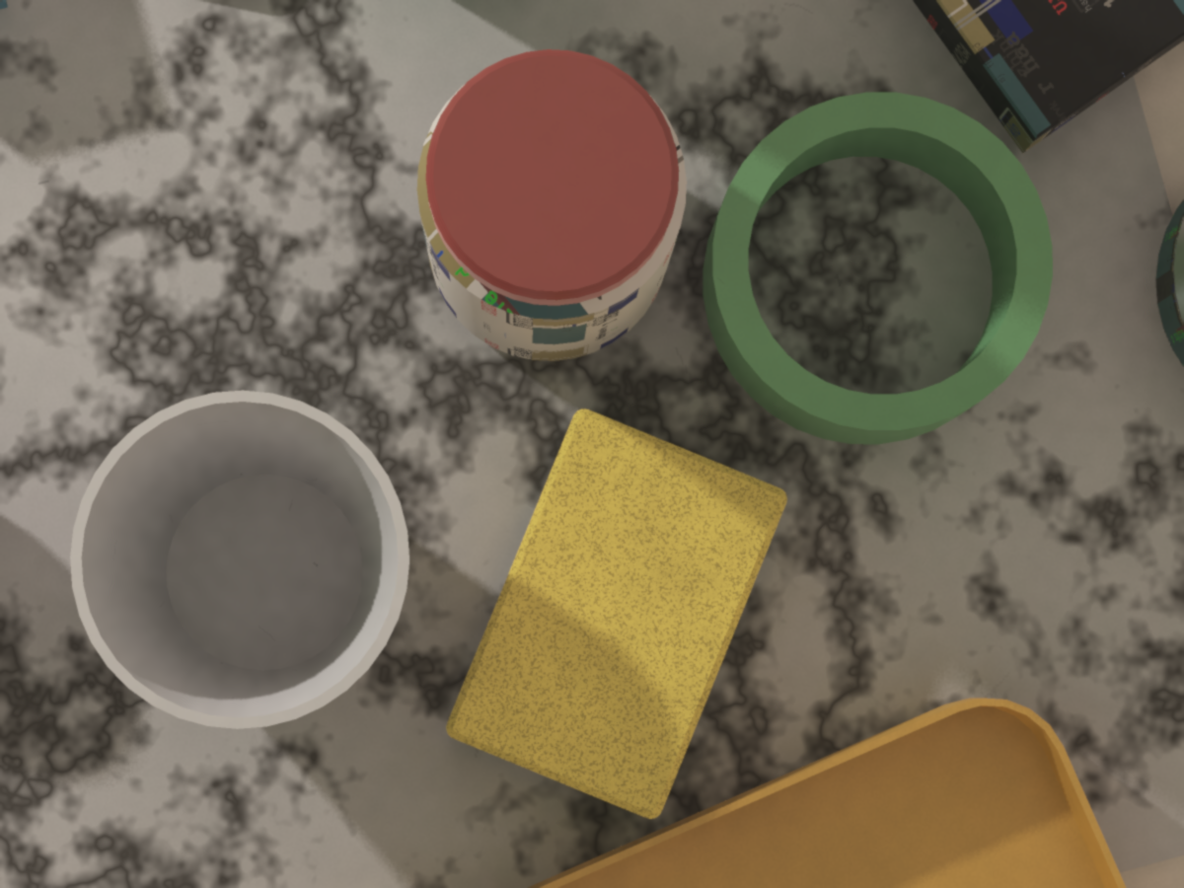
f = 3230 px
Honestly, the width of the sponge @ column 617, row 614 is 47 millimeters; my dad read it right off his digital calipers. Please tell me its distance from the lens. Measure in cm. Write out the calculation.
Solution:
Physical size = 4.7 cm (given)
Edge pixels: (510, 569), (723, 657)
Size in the image = √((723 - 510)² + (657 - 569)²) = 230 px
Depth = focal length · physical size / size in the image = 3230 · 4.7 / 230 = 66.0 cm
